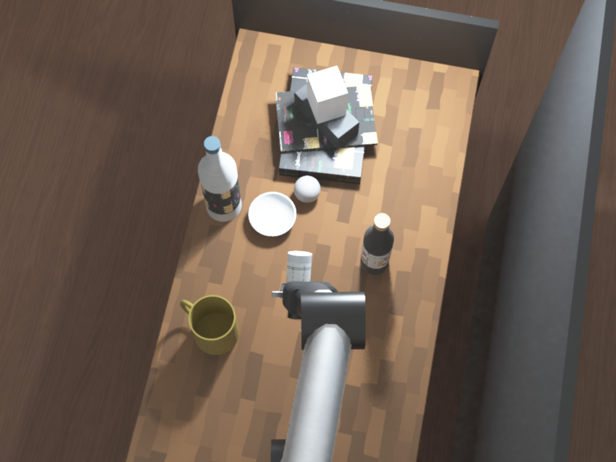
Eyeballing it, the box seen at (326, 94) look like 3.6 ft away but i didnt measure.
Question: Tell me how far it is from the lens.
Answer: Roughly 6.8 ft.

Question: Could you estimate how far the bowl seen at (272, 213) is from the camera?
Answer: Looks like 7.2 ft.

